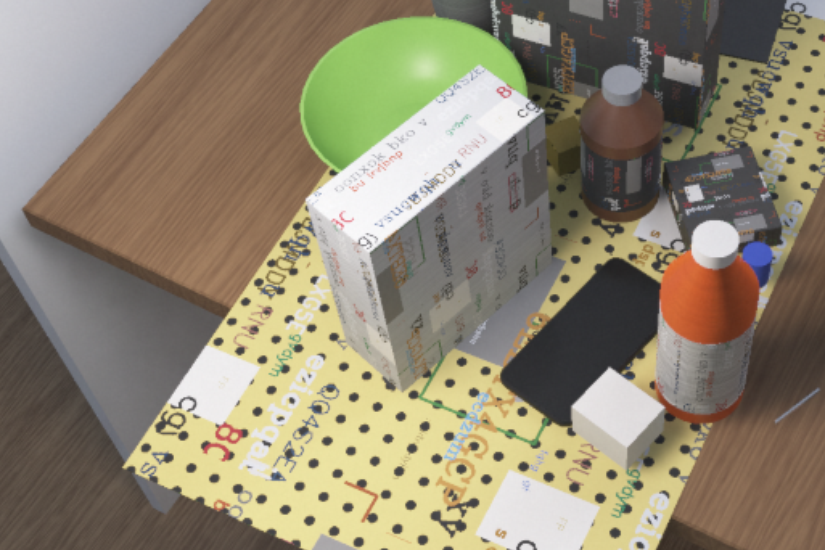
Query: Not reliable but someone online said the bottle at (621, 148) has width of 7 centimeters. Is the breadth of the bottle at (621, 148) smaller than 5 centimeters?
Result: no
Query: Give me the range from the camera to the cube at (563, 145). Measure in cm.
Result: about 117 centimeters
